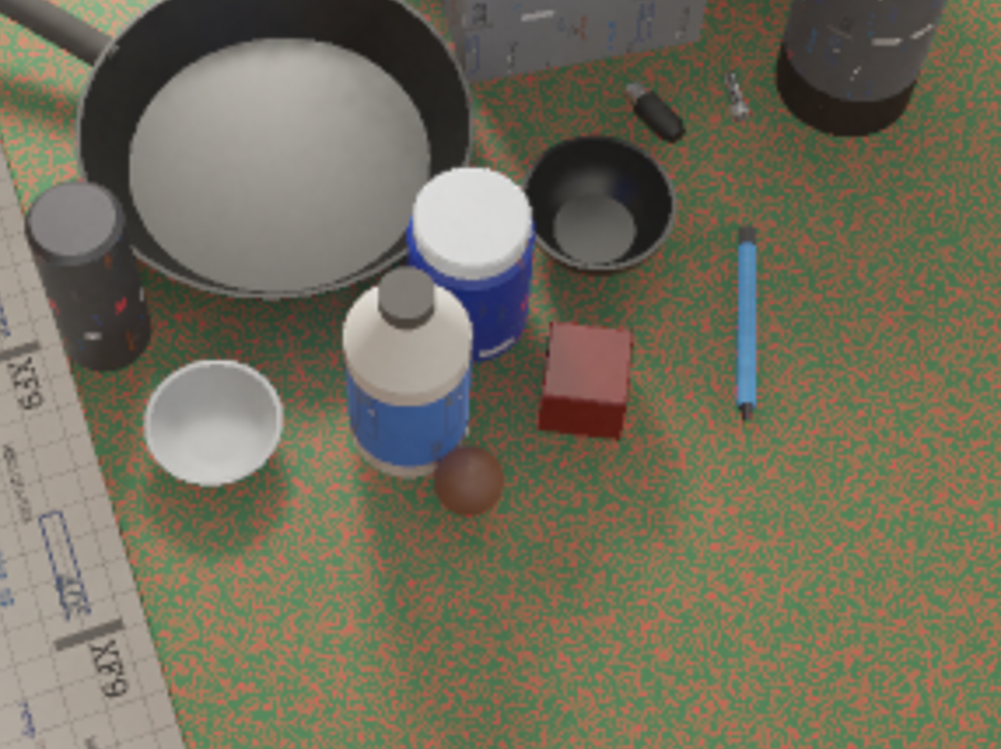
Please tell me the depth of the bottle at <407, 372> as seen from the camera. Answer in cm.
105.6 cm
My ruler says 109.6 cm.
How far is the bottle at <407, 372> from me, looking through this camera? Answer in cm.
109.6 cm
